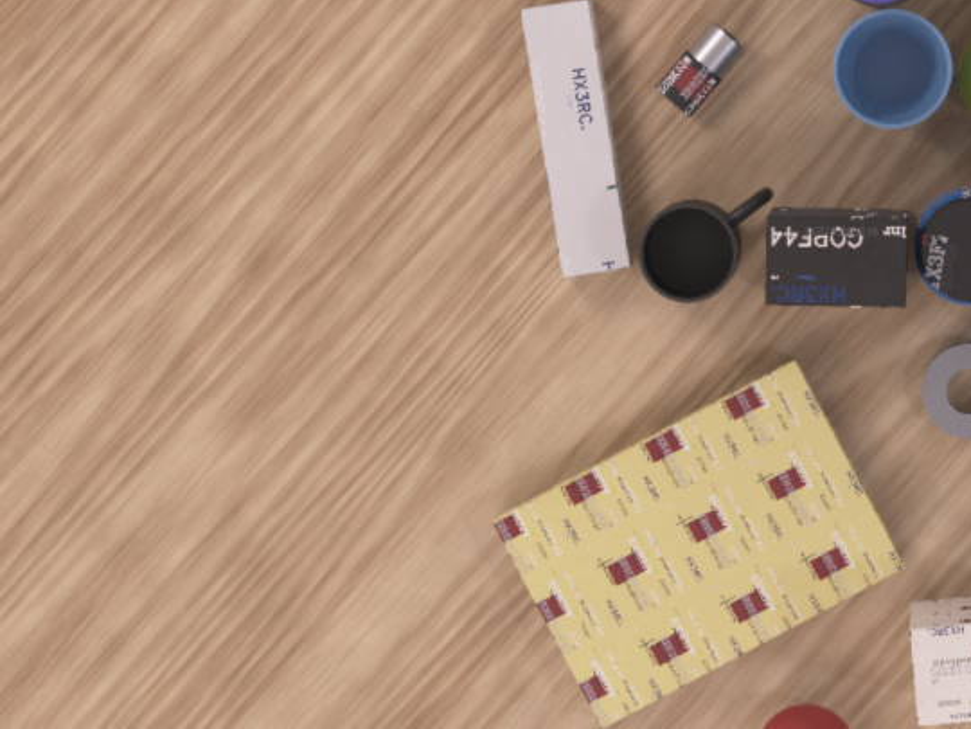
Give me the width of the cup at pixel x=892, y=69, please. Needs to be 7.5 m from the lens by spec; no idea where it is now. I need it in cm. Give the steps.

Depth ~ 368.9 cm
Endpoints: (833, 69), (950, 69)
Span in pixels = 950 - 833 = 117 px
Focal length ~ 5320 px
Physical span = depth * span in pixels / focal length = 368.9 * 117 / 5320 = 8.1 cm
